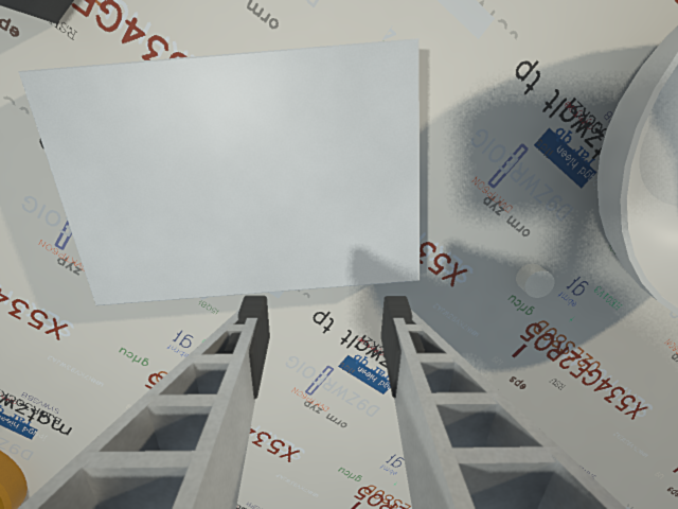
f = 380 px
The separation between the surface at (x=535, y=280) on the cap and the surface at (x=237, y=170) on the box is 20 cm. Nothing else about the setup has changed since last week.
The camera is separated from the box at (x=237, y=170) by 20.7 cm.
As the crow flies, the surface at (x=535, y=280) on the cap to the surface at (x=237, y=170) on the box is 20 cm.
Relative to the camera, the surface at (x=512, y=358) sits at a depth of 28.9 cm.
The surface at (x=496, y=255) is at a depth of 25.9 cm.
